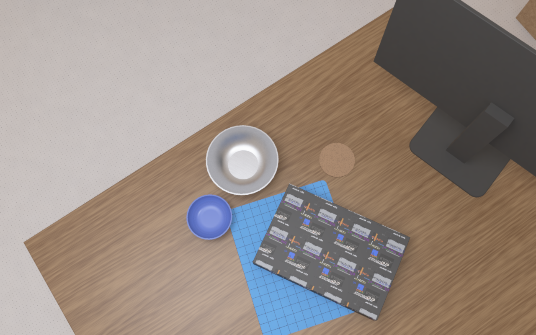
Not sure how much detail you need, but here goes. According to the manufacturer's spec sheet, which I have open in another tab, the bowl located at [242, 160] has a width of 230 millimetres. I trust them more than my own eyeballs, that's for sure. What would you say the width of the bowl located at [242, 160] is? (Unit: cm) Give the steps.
Physical size: about 23.0 cm (from the question)
Answer: 23.0 cm
